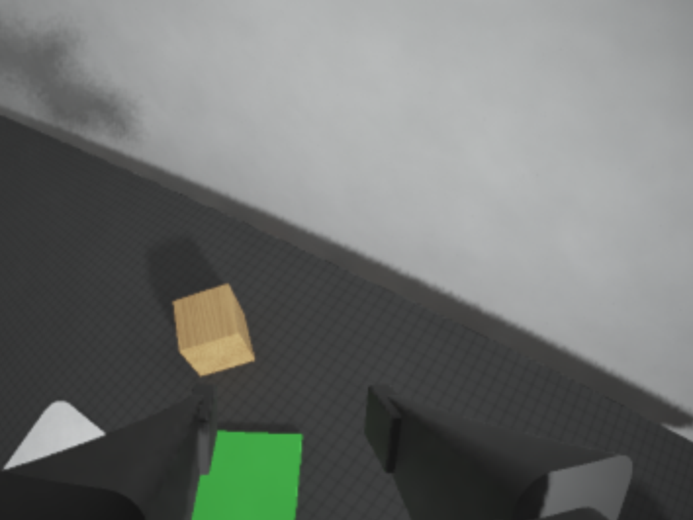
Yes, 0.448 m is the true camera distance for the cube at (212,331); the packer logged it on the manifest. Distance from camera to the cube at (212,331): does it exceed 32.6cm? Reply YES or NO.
YES
